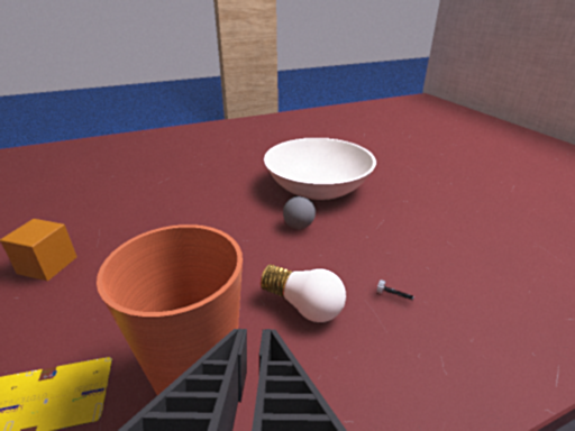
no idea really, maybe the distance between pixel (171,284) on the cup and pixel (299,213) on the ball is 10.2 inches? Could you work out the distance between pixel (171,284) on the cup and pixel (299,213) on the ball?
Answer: 7.7 inches.
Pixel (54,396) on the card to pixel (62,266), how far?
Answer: 6.4 inches.
